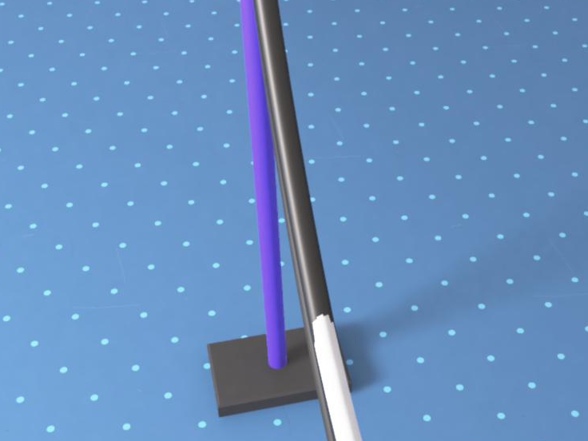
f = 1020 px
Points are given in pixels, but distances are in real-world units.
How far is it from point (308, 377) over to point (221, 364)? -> Approx. 6.6cm.
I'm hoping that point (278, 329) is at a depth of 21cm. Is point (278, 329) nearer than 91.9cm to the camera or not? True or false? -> True.
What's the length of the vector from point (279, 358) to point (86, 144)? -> Approx. 35.2cm.
